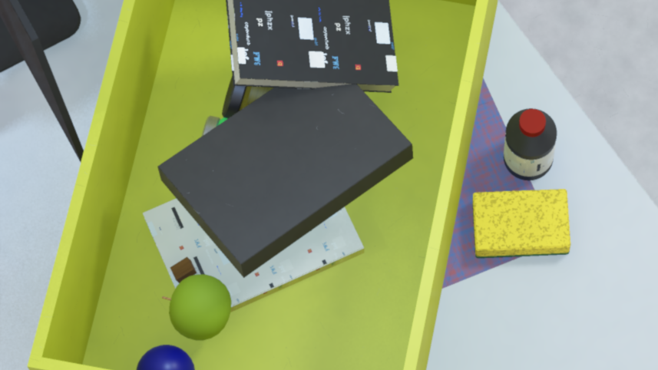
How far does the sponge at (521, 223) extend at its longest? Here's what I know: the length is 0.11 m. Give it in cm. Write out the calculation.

Actual size = 11.0 cm (given)
So the length is 11.0 cm.
